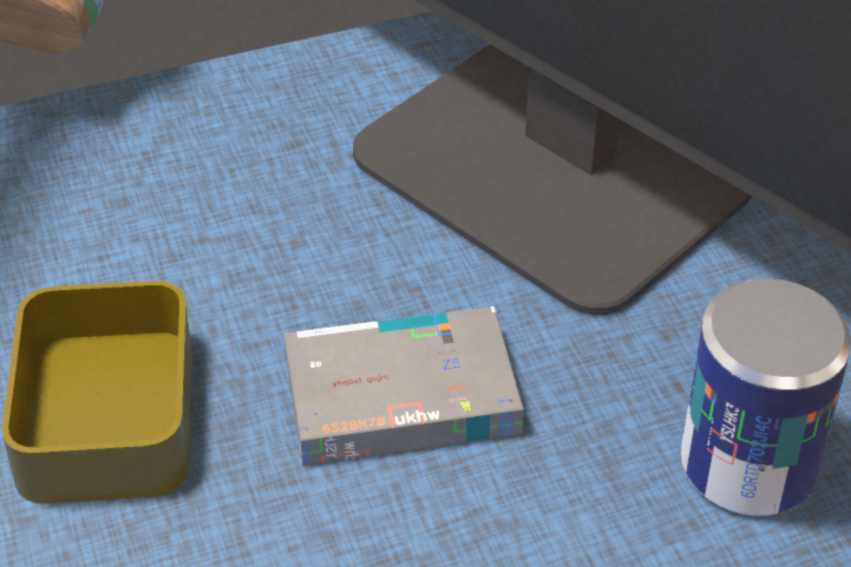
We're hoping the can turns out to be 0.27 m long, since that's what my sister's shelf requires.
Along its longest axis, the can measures 0.13 m.
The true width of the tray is 0.1 m.
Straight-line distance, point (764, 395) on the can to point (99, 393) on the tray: 0.37 m.
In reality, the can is 0.07 m wide.
